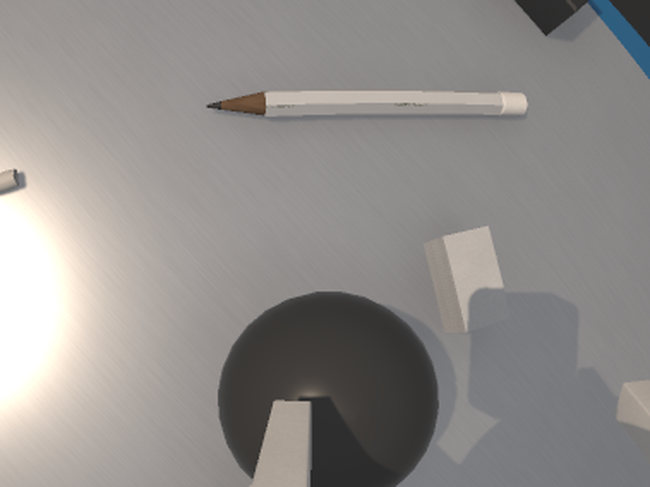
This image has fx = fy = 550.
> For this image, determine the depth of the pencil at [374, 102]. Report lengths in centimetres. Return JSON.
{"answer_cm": 20.7}
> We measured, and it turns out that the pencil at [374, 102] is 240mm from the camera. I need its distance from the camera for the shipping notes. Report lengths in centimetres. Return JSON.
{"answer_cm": 24}
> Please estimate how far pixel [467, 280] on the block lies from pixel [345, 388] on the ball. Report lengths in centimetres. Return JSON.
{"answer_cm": 9.7}
